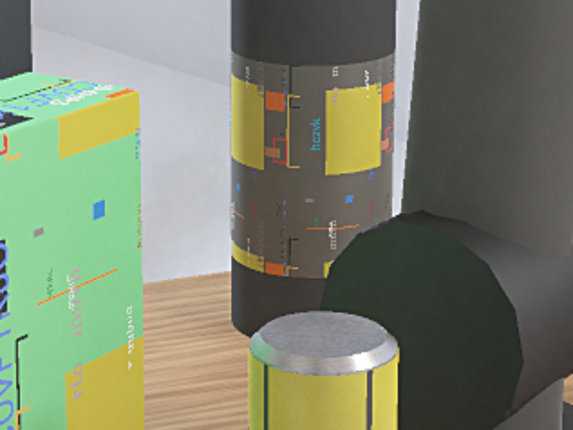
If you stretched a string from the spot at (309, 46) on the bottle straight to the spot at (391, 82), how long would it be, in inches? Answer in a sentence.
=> Going straight from the spot at (309, 46) on the bottle to the spot at (391, 82) covers 2.3 inches.
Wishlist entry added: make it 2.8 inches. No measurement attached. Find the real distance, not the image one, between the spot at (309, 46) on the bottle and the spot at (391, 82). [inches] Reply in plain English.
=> Straight-line distance, the spot at (309, 46) on the bottle to the spot at (391, 82): 2.3 inches.
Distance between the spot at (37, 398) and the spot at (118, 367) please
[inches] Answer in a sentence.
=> The 3D distance between the spot at (37, 398) and the spot at (118, 367) comes to 1.9 inches.
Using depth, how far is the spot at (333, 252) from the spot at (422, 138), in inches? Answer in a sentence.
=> From the spot at (333, 252) to the spot at (422, 138) it is 9.6 inches.
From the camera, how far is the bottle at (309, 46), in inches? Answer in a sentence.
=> Measured from the camera, the bottle at (309, 46) is 39.1 inches away.
